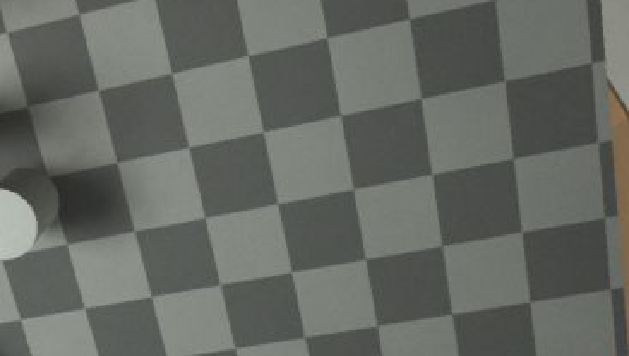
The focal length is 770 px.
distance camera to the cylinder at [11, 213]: 27.8 cm
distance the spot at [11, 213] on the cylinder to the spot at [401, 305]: 16.6 cm
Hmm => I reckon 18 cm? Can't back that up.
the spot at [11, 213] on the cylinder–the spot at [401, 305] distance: 16.6 cm
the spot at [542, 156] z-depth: 32.5 cm
